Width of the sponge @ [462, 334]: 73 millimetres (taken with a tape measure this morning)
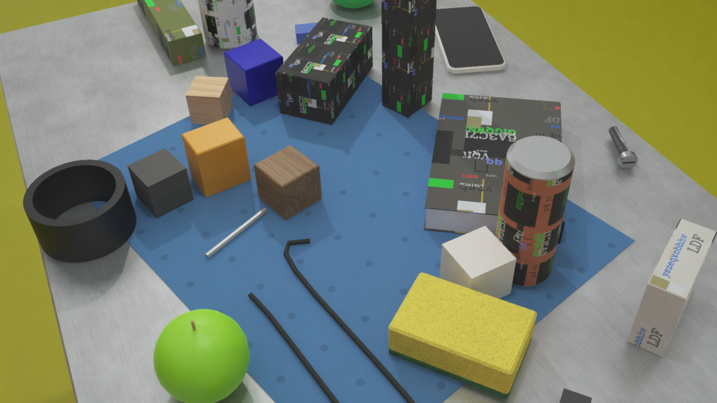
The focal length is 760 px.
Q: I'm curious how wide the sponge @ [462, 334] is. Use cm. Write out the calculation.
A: True span: about 7.3 cm, as given
So the width is 7.3 cm.
